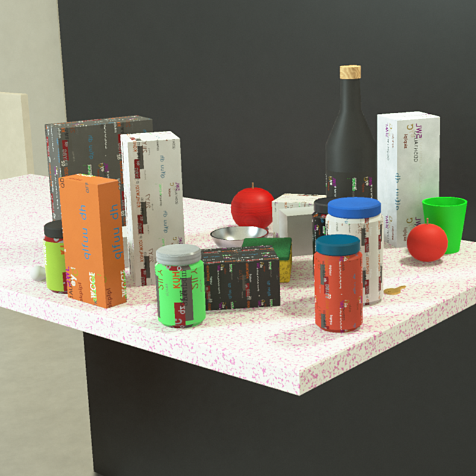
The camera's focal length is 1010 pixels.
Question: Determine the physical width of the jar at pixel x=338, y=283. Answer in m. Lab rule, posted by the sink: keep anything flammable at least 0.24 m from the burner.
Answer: 0.06 m.

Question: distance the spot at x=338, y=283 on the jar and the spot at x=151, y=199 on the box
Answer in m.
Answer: 0.35 m.

